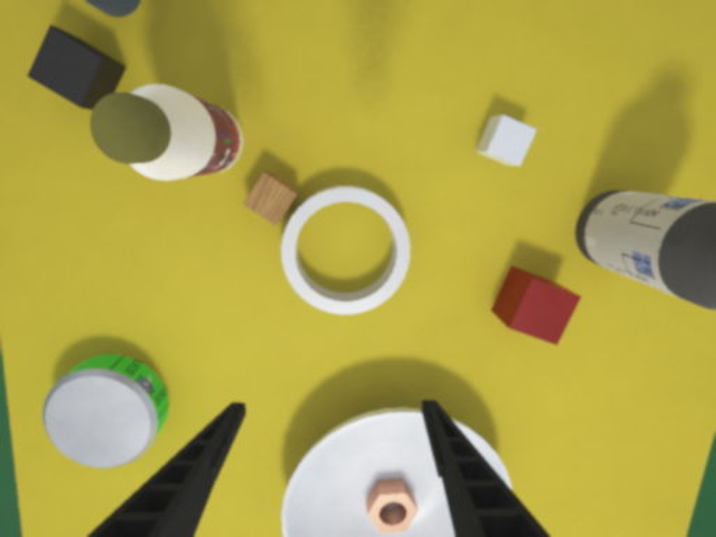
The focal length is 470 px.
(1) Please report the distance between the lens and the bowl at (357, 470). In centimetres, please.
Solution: It's about 41.5cm away.
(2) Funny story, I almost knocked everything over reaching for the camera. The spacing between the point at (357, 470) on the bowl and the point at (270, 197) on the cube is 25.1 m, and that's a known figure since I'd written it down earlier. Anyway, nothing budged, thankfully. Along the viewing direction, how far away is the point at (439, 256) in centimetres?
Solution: 37.8cm.
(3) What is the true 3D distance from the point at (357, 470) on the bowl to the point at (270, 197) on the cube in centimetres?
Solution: It looks closer to 25.1cm, so I'd double-check that 25.1 m.
